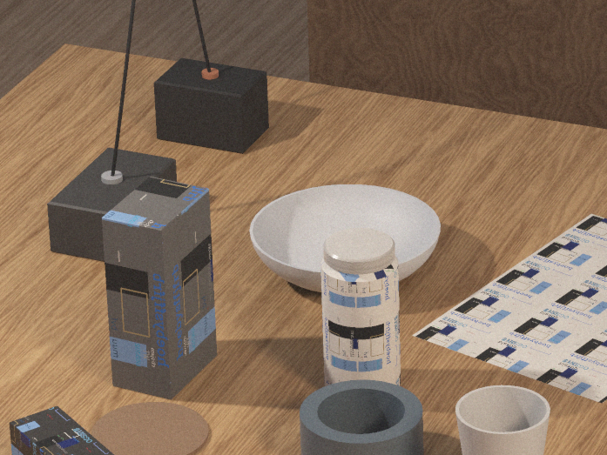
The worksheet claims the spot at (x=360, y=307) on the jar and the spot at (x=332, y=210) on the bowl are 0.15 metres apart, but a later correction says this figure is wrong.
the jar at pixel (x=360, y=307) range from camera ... 2.89 metres
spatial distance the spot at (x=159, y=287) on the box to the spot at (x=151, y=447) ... 0.14 metres
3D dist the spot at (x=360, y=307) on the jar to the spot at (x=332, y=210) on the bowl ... 0.34 metres
